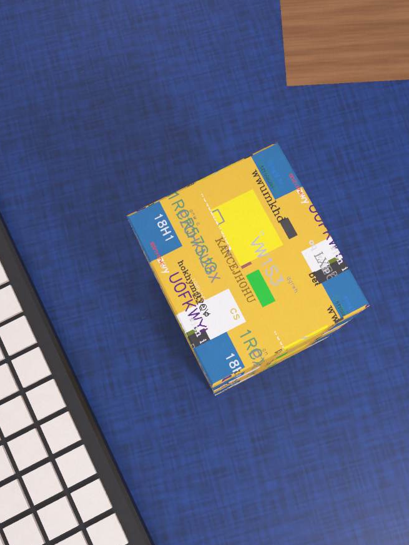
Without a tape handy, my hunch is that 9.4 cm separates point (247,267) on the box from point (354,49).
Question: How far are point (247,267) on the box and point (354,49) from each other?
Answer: 21.3 cm

